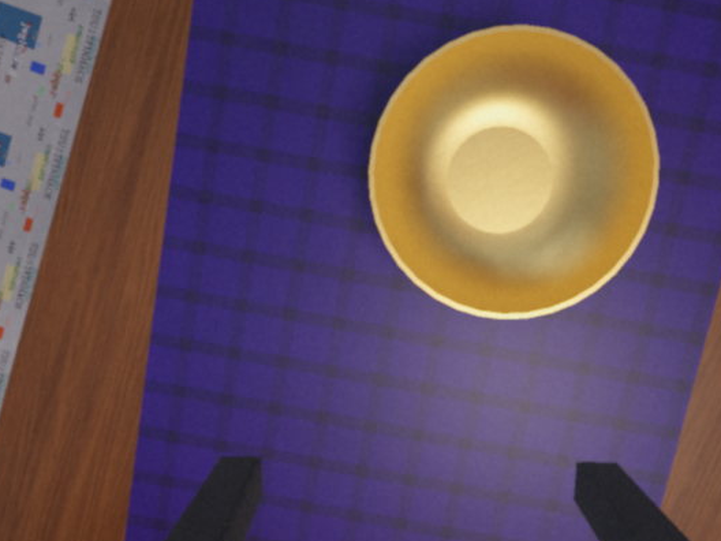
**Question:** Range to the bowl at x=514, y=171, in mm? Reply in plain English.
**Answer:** Relative to the camera, the bowl at x=514, y=171 sits at a depth of 410 mm.

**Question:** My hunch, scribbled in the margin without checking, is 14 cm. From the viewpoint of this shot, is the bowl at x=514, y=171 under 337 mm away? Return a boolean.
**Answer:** False

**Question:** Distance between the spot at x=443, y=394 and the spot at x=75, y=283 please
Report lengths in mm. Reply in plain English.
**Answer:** The direct distance between the spot at x=443, y=394 and the spot at x=75, y=283 works out to 288 mm.

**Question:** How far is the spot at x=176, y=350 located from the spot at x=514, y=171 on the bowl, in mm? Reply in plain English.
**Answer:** The distance from the spot at x=514, y=171 on the bowl to the spot at x=176, y=350 is 282 mm.

